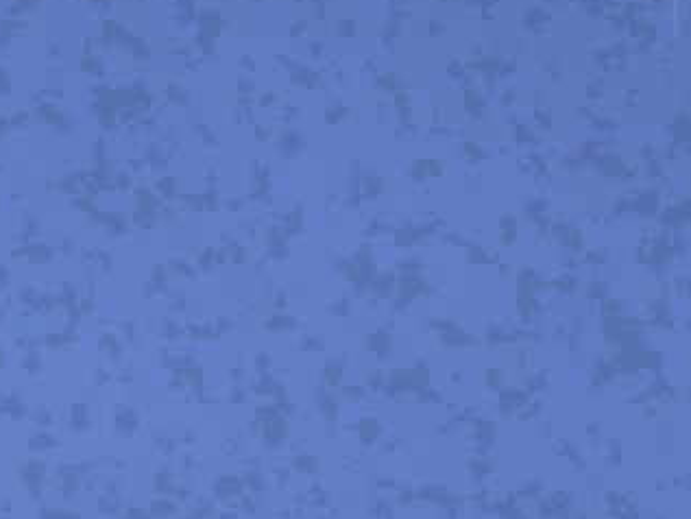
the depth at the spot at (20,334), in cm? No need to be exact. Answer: 21
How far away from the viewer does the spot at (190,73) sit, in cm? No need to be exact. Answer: 20
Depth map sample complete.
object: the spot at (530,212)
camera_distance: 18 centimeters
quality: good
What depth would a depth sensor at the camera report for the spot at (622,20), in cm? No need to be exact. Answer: 18
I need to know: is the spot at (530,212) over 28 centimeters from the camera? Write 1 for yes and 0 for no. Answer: 0
